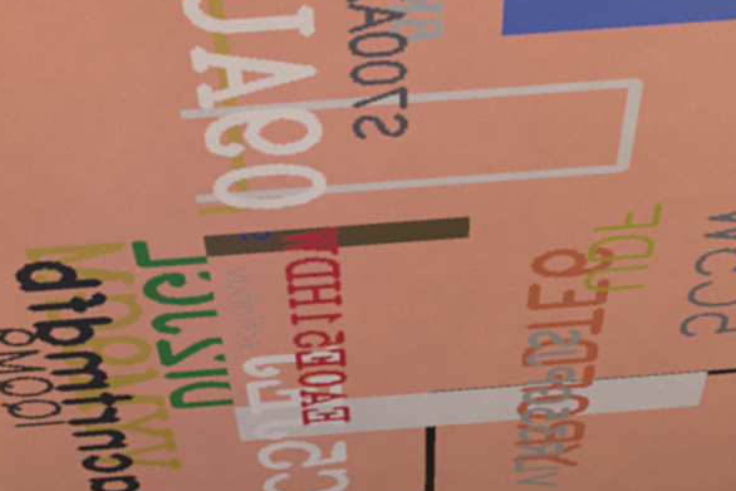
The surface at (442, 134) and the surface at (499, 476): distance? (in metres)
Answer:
0.107 m
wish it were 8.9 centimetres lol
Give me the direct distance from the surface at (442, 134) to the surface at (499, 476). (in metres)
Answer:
0.107 m
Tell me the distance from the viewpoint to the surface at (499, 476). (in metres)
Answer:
0.327 m
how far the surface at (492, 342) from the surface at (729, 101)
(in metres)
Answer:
0.066 m
